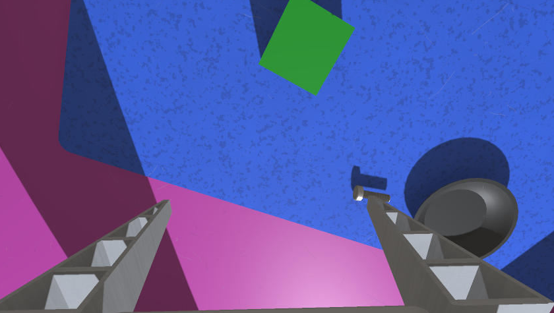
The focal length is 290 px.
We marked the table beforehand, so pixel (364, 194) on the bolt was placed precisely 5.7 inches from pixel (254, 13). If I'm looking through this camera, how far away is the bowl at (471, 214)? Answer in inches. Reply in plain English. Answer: Along the camera's viewing axis, the bowl at (471, 214) is 8.9 inches out.
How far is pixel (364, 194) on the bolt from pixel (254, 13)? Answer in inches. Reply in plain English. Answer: Measured point to point, pixel (364, 194) on the bolt and pixel (254, 13) are 5.7 inches apart.
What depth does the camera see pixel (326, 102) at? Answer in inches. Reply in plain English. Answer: Pixel (326, 102) is at a depth of 7.8 inches.
